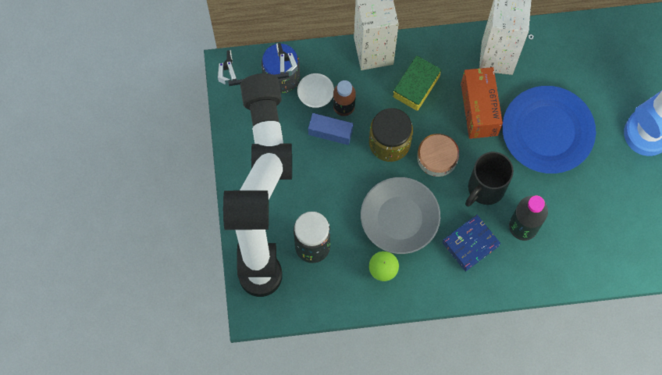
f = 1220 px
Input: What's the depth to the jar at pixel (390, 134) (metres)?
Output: The jar at pixel (390, 134) sits about 2.46 metres away.
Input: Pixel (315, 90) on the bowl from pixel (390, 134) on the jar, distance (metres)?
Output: I get 0.22 metres.
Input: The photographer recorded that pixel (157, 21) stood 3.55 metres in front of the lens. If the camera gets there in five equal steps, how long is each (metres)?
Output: That comes to 0.71 metres.
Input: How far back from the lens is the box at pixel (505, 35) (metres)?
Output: 2.42 metres from the camera.
